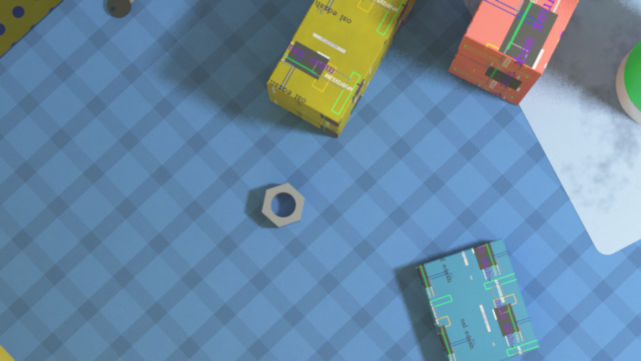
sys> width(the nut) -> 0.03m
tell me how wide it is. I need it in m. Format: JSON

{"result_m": 0.03}

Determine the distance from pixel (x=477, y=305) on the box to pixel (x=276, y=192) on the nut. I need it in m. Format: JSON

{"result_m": 0.17}

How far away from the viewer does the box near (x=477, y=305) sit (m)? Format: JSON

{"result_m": 1.36}

